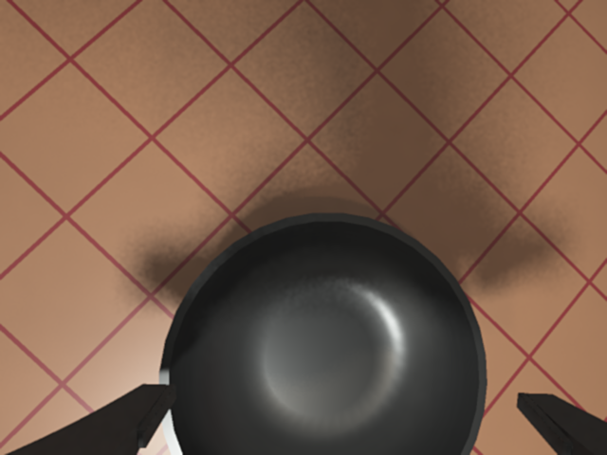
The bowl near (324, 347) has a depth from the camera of 6 inches.
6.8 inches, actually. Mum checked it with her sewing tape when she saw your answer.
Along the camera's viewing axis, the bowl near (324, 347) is 6.8 inches out.
